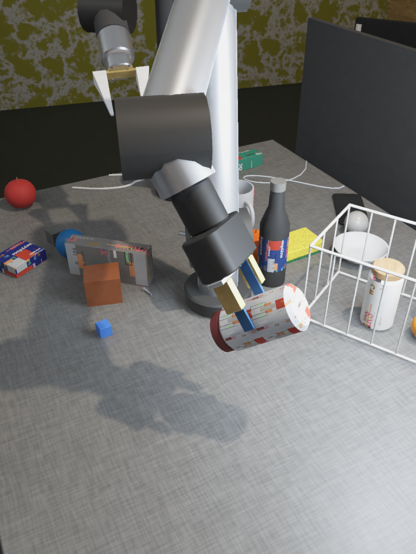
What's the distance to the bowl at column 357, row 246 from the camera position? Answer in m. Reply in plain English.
About 1.252 metres from the camera.
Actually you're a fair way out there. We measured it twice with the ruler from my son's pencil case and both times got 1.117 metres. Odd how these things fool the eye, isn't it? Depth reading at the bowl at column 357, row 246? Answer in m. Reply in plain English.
That's 1.117 metres.
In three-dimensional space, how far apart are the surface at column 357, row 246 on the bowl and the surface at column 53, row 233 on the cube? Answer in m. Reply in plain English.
Straight line: 0.625 metres.
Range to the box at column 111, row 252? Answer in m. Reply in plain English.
The camera is 0.991 metres from the box at column 111, row 252.
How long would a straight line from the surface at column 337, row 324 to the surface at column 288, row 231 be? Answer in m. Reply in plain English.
I get 0.182 metres.
